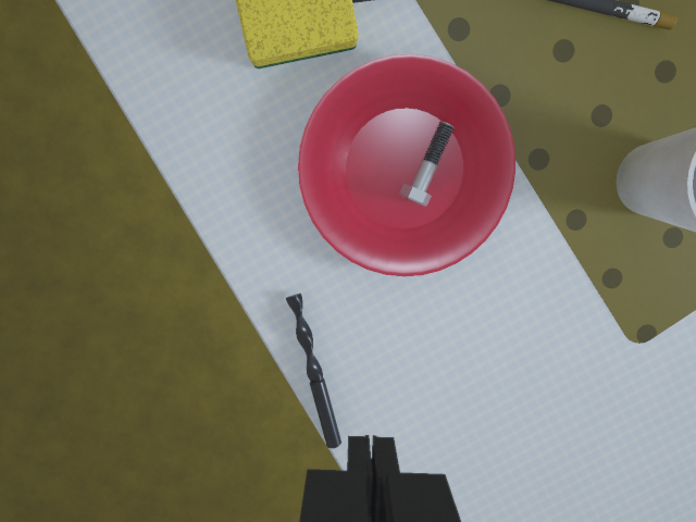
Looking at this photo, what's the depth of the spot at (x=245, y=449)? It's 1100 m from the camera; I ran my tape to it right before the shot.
That 1100 m doesn't fit this picture. I'd estimate 1134 mm.
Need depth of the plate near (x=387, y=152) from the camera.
361 mm
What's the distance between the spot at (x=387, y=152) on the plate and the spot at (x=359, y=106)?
38 mm
